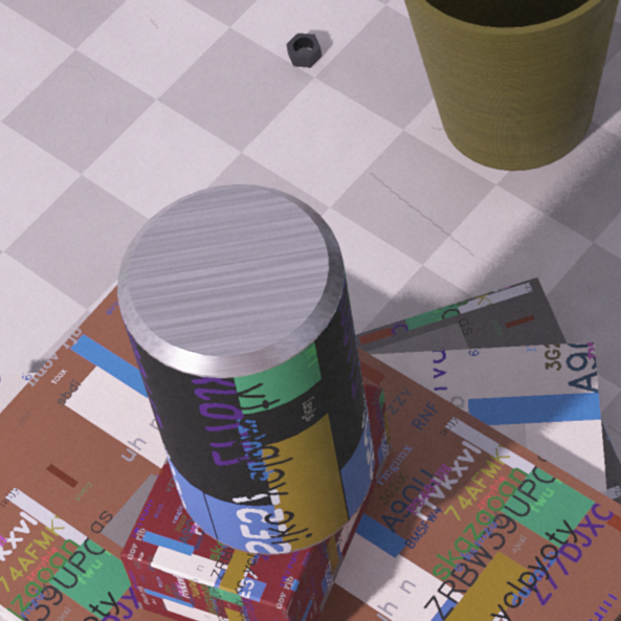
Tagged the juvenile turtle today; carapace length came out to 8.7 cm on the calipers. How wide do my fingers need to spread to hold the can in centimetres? ~6.4 cm
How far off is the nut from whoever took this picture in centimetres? ~94 cm
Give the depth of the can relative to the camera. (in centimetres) ~62.9 cm
